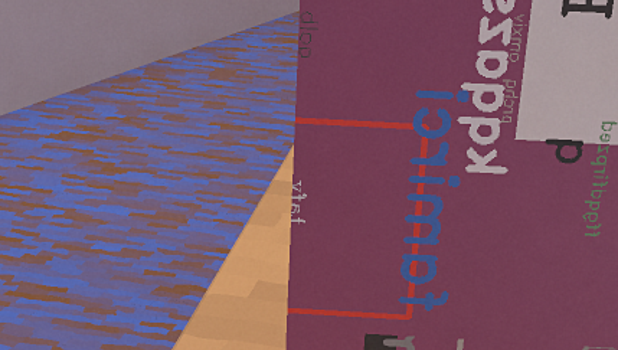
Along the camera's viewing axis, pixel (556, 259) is 27 cm out.
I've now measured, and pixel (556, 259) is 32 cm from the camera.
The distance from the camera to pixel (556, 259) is 32 cm.
